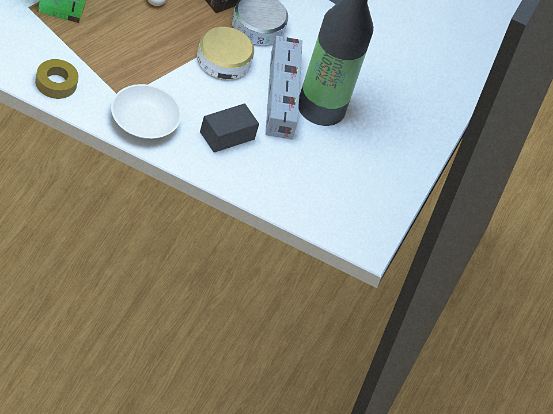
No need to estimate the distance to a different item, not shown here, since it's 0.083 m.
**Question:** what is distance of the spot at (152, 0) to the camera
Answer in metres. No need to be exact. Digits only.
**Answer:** 3.4

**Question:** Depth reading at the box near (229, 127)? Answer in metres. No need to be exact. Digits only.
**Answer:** 3.3

